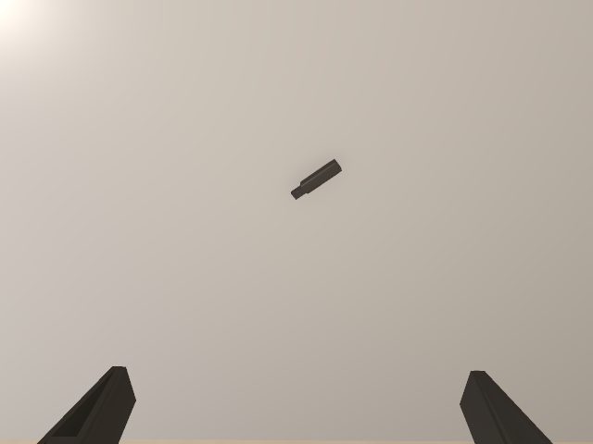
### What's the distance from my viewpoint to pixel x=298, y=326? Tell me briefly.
The camera is separated from pixel x=298, y=326 by 44.3 centimetres.

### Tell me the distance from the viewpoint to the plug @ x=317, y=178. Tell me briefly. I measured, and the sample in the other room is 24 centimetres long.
Along the camera's viewing axis, the plug @ x=317, y=178 is 34.3 centimetres out.

